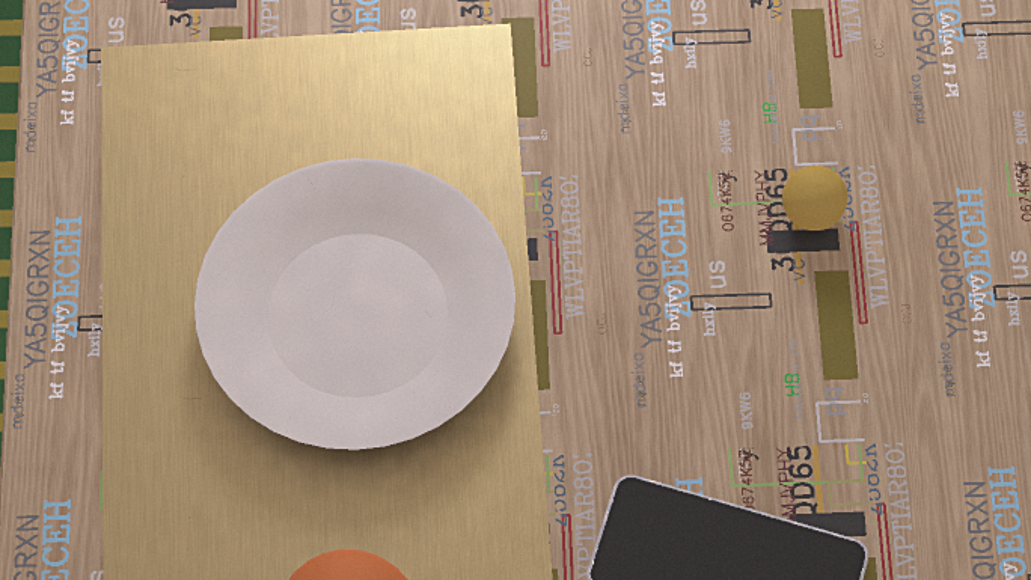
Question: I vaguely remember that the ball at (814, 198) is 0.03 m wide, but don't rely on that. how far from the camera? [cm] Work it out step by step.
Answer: True span ≈ 3.8 cm
Edge pixels: (783, 198), (846, 198)
Apparent span = 846 - 783 = 63 px
Focal length ≈ 2270 px
Distance from the camera = focal length · true span / apparent span = 2270 · 3.8 / 63 = 136.9 cm
